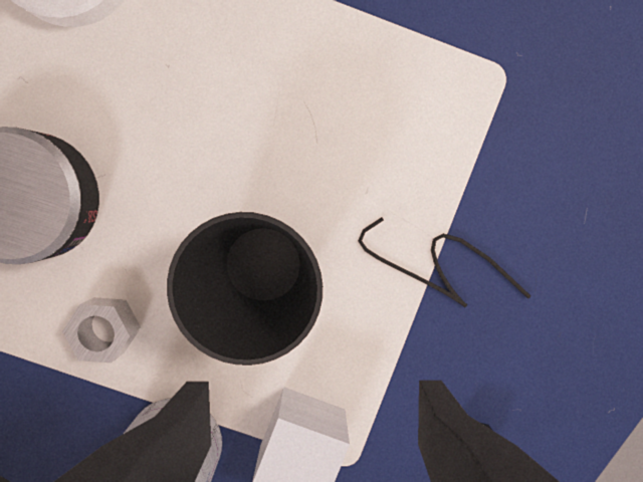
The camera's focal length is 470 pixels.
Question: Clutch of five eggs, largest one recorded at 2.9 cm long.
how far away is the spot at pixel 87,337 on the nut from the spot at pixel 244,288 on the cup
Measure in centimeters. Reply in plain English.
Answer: Somewhere around 11.2 cm.

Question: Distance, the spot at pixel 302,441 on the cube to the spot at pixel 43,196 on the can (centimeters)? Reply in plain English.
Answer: Close to 21.9 cm.

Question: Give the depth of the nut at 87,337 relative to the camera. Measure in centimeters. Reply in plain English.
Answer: 32.2 cm or so.

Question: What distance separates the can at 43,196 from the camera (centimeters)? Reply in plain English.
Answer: Roughly 28.7 cm from the viewpoint.

